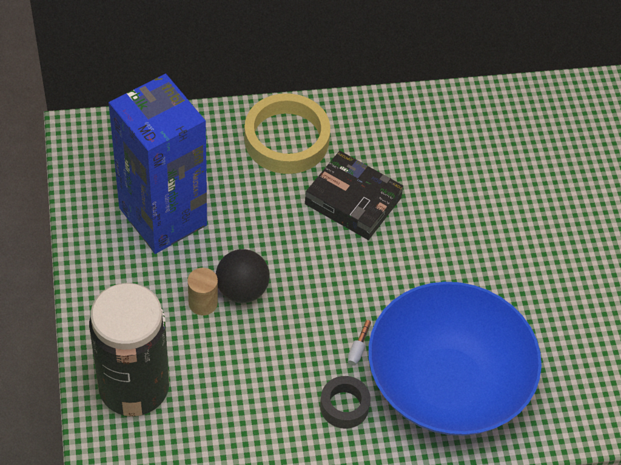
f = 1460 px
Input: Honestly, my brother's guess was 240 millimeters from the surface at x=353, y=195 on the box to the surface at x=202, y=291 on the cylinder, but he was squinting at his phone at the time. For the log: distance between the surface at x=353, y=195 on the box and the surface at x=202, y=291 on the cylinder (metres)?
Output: about 0.21 metres
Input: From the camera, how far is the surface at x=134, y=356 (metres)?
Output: about 1.36 metres
